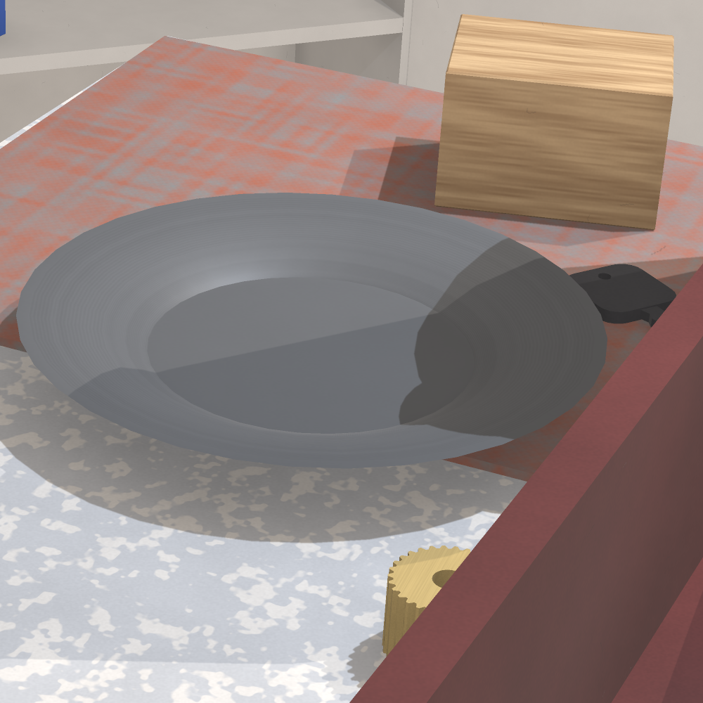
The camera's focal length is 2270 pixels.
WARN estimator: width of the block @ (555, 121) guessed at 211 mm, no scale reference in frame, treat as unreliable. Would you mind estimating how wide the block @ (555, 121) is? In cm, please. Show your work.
Depth ~ 67.2 cm
Edges: (443, 109), (667, 133)
Span in pixels = sqrt((667 - 443)**2 + (133 - 109)**2) = 225 px
True span = depth * span in pixels / focal length = 67.2 * 225 / 2270 = 6.7 cm
